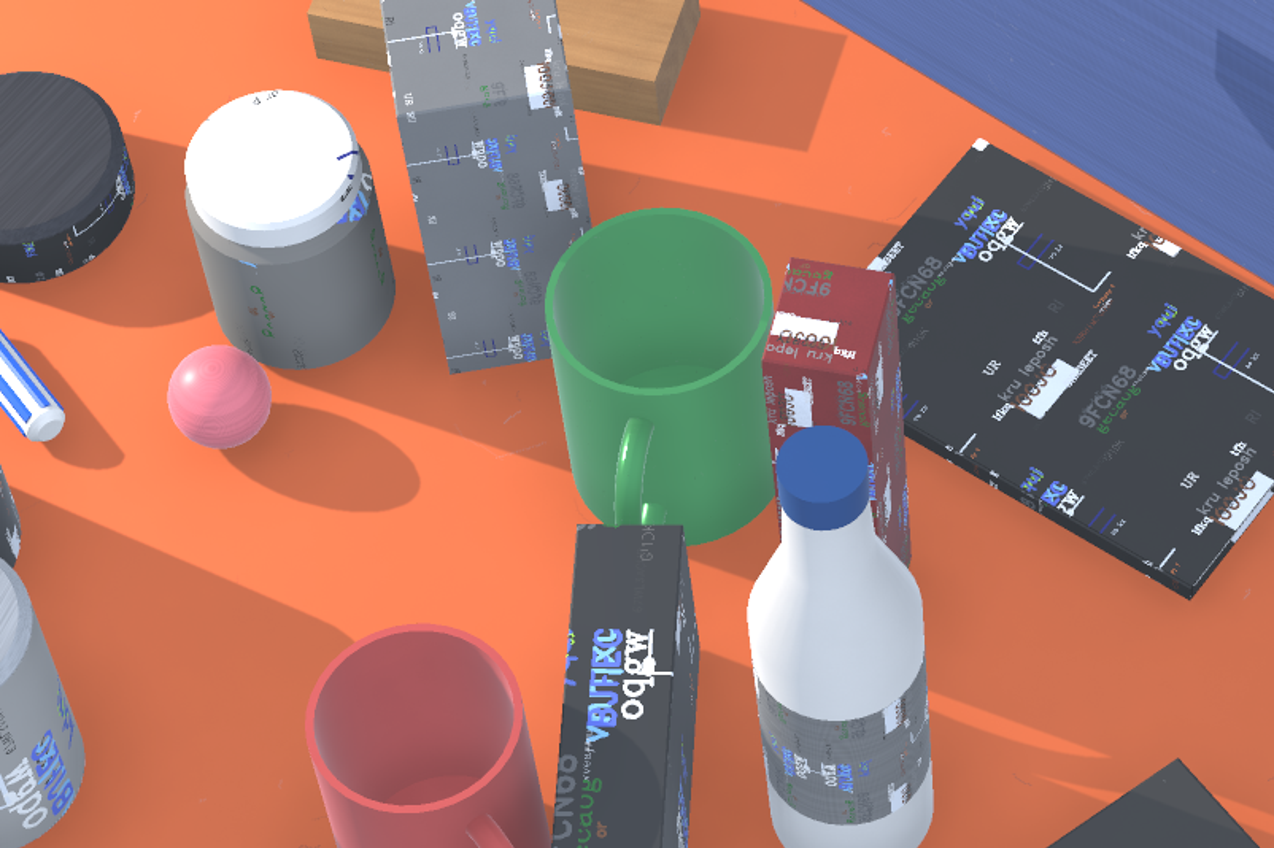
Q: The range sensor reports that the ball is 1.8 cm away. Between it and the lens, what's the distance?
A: 1.8 cm can't be right. It looks like about 1.77 metres.
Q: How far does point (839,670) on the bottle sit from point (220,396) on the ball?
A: Roughly 0.33 metres
